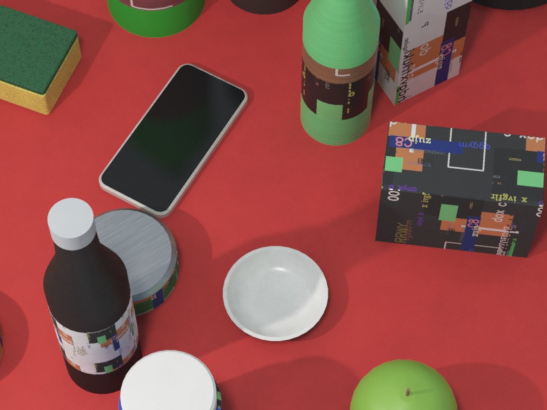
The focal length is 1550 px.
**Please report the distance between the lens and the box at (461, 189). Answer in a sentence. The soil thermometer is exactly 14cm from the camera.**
Its depth is about 119cm.

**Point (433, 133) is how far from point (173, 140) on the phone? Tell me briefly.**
Straight line: 23cm.

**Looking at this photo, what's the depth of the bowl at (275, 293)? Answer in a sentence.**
It's 124cm away.

